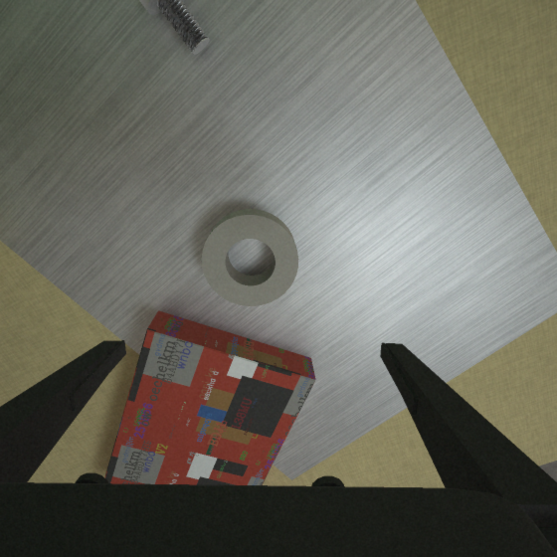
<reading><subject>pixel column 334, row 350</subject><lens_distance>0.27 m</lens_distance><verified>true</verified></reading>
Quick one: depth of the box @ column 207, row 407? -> 0.251 m
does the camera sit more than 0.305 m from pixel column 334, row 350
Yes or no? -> no
